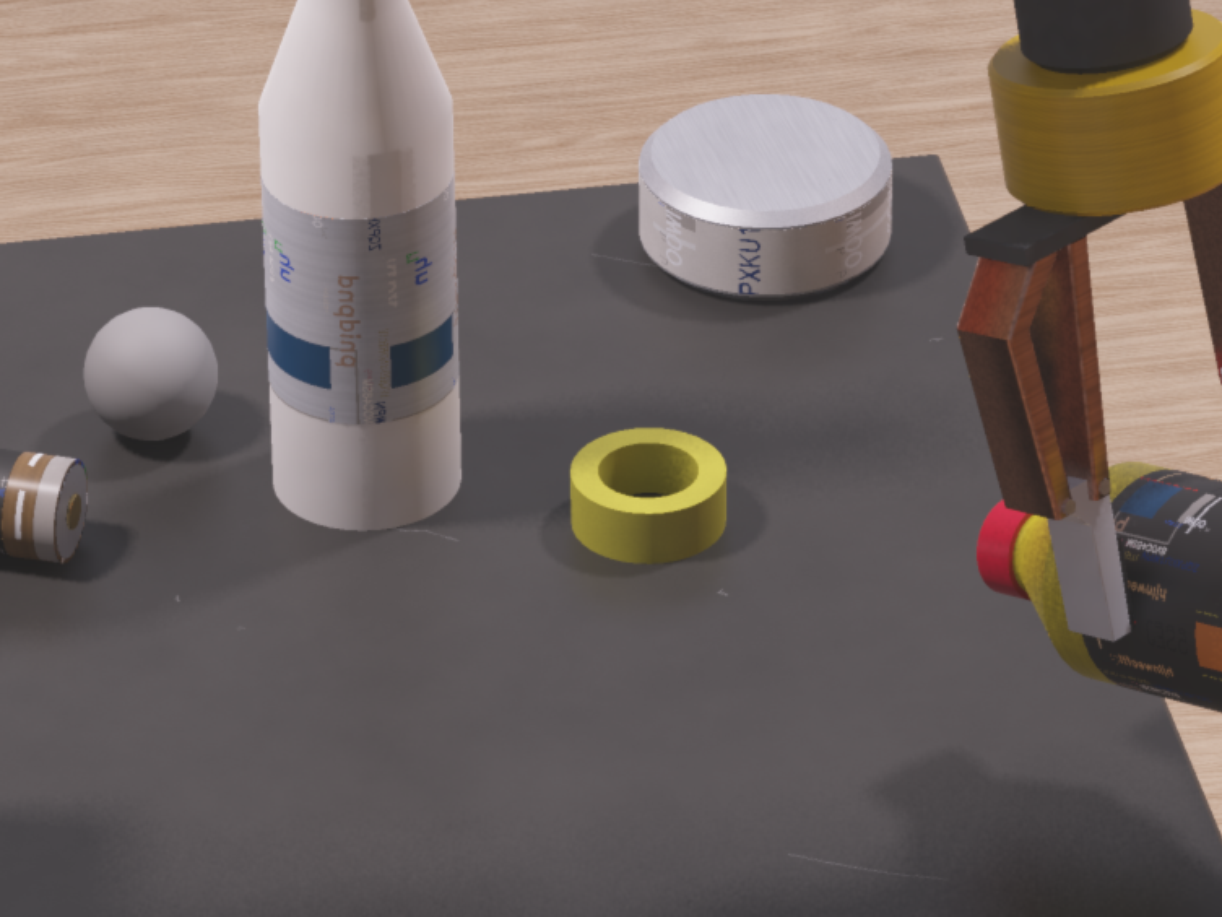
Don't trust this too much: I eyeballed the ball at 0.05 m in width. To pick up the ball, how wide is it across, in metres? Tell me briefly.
roughly 0.04 m
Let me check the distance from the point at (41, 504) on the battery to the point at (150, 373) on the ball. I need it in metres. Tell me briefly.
0.07 m or so.
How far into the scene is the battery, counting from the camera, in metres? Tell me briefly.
Roughly 2.18 m from the viewpoint.
